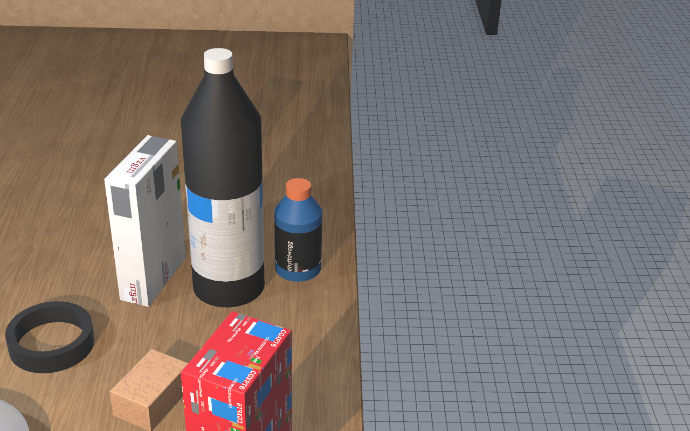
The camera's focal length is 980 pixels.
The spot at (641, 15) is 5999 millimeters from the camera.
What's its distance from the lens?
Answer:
5999 millimeters.
